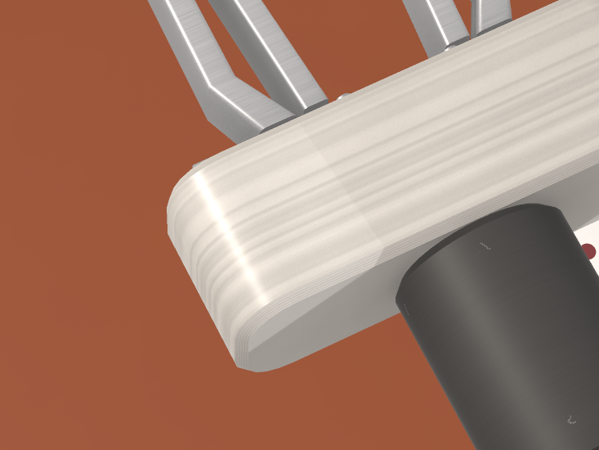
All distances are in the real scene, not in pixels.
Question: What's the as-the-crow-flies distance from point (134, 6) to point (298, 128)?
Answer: roughly 122.1 cm

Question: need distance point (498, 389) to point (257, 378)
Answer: Around 113.9 cm, point to point.

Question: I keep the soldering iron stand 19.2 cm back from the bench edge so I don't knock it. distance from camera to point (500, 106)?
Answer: Close to 83.2 cm.

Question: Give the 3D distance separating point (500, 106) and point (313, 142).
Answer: Roughly 5.4 cm in a straight line.

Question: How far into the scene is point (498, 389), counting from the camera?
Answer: The depth is 80.9 cm.

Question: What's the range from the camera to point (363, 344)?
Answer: That's 195.3 cm.

